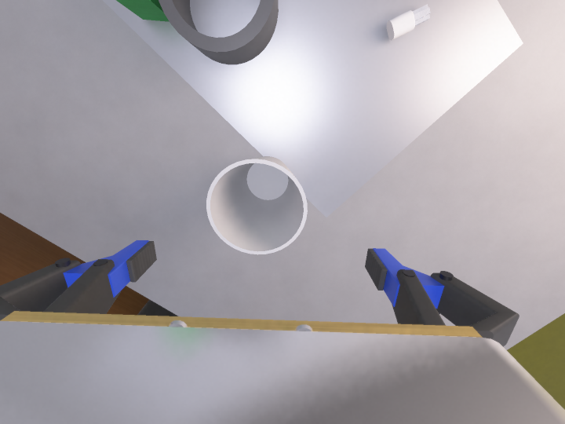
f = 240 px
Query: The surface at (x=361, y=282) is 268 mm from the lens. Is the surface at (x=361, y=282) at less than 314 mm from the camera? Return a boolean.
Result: true
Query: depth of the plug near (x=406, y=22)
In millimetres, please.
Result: 176 mm
